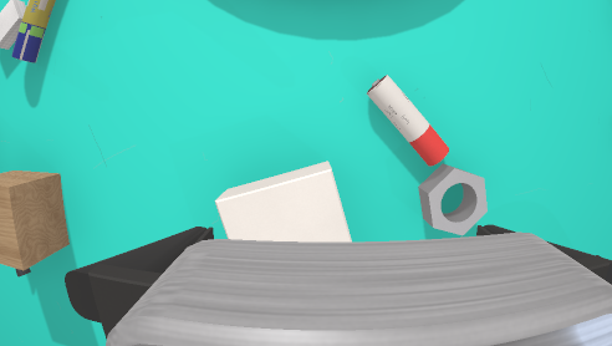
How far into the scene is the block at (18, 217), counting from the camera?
Around 0.142 m.
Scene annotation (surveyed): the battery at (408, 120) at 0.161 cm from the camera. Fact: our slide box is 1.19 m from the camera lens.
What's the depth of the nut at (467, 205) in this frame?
It's 0.175 m away.
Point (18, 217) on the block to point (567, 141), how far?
That's roughly 0.326 m.
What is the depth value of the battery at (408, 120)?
I think there's been a mix-up: it looks like 0.161 m, not 0.161 cm.
